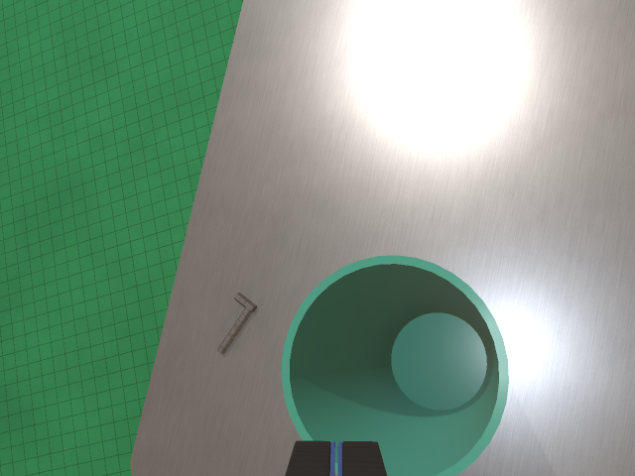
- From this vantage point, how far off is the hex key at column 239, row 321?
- 34.7 cm.
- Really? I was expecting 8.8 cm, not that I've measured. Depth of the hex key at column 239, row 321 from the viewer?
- 34.7 cm.
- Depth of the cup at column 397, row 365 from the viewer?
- 31.4 cm.
